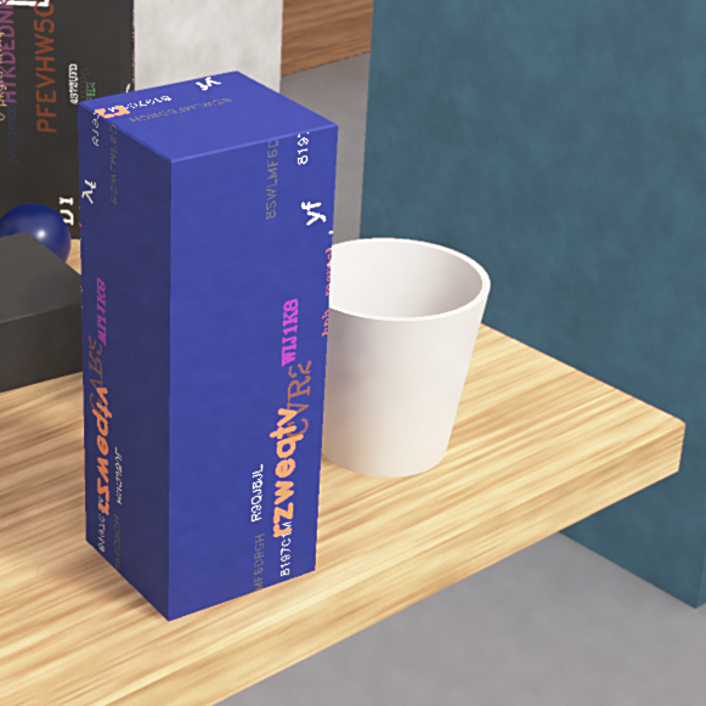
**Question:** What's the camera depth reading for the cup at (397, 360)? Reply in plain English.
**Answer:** The depth is 827 mm.

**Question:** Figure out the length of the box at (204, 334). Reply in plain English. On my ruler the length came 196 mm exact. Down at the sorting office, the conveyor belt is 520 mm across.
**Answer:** That's given as 196 mm.

